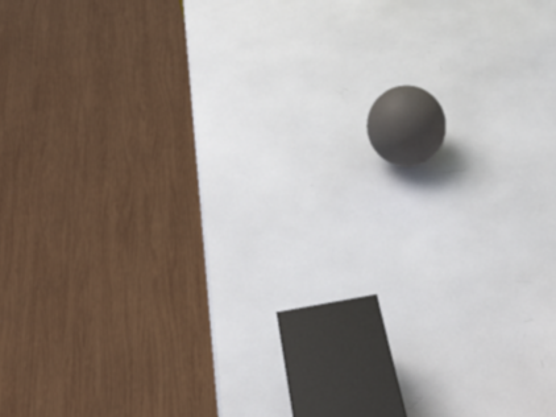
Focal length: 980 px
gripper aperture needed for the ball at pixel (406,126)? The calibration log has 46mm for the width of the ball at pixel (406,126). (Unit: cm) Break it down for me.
Real size ≈ 4.6 cm (as stated)
No estimate is needed, so the answer is 4.6 cm.
